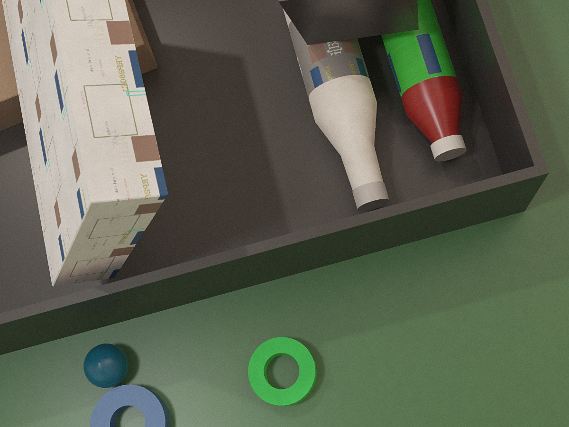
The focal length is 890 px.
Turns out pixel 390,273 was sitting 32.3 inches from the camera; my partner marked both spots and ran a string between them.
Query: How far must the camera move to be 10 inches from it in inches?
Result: Going by the figure you gave, it's 22.3 inches.
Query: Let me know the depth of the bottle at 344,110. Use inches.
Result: It's 31.5 inches away.
